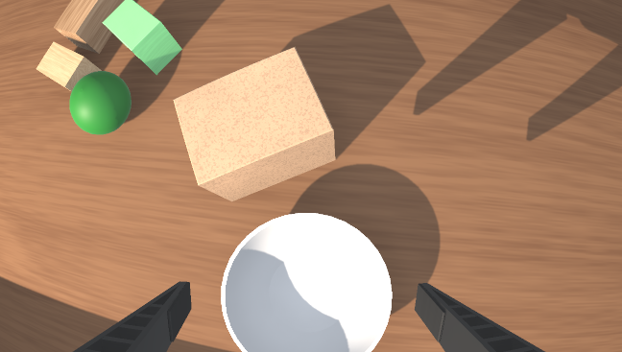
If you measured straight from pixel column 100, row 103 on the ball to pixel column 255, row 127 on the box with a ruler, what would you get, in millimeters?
154 mm

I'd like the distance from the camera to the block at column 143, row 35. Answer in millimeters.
279 mm

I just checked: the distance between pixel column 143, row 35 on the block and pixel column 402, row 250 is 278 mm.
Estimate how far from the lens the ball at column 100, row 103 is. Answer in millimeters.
260 mm

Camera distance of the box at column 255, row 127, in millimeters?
218 mm

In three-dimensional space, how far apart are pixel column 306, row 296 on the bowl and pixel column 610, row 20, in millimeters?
449 mm

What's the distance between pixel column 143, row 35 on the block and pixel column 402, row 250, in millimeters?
278 mm

